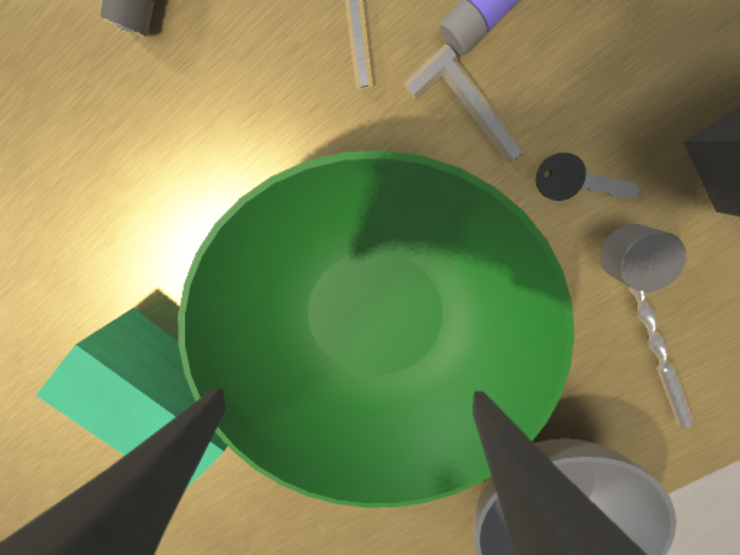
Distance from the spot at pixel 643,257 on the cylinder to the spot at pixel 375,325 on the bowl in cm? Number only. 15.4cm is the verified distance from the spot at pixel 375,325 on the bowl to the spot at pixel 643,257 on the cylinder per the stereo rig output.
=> 15.4
